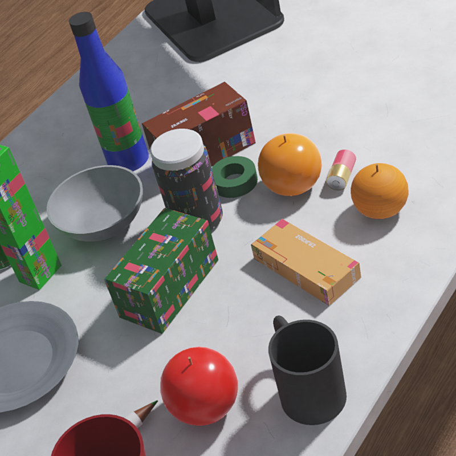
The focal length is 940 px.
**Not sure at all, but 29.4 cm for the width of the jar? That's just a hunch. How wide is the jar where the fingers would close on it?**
~6.6 cm

